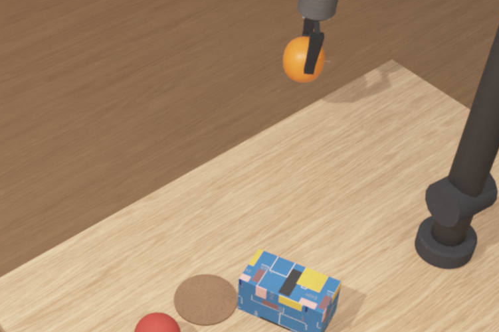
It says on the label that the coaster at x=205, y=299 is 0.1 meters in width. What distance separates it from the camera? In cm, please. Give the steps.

Real span = 10.0 cm (your figure)
Opposite edges: (174, 300), (236, 300)
Span in pixels = 236 − 174 = 62 px
Focal length ≈ 810 px
Depth = focal length × real span ÷ span in pixels = 810 × 10.0 ÷ 62 = 130.6 cm
